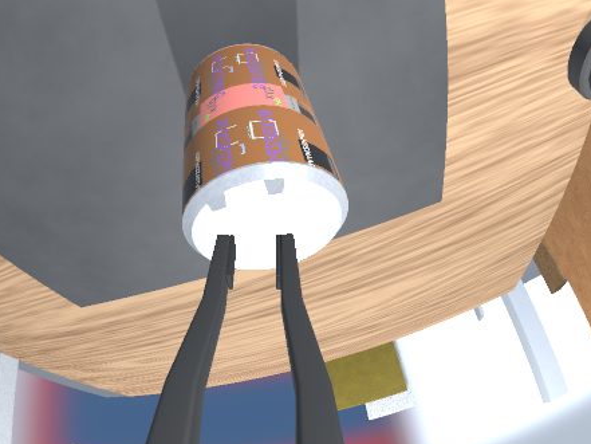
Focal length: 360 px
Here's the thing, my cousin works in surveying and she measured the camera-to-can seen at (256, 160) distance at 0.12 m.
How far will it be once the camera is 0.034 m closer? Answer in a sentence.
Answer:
Going by the figure you gave, it's 0.086 m.
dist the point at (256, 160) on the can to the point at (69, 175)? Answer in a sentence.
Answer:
It comes to 0.181 m.
